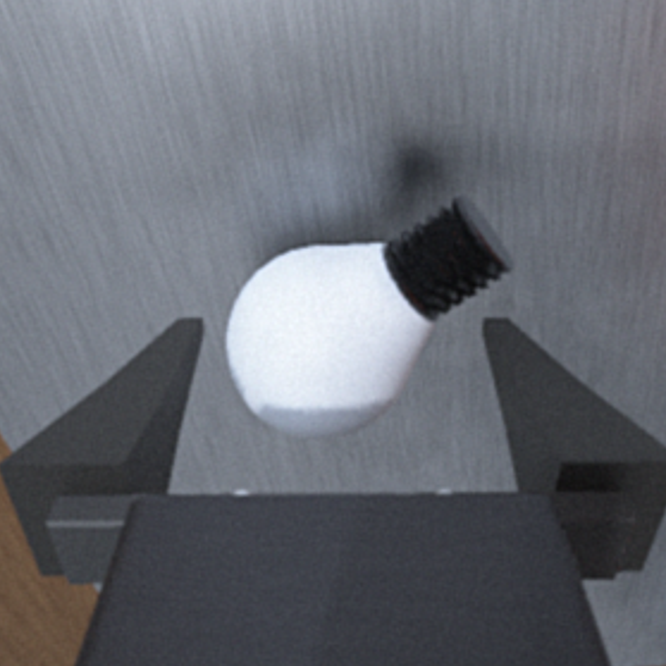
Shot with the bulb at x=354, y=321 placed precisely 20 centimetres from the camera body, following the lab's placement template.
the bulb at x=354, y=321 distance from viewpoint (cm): 20
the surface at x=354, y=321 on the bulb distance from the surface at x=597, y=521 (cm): 9
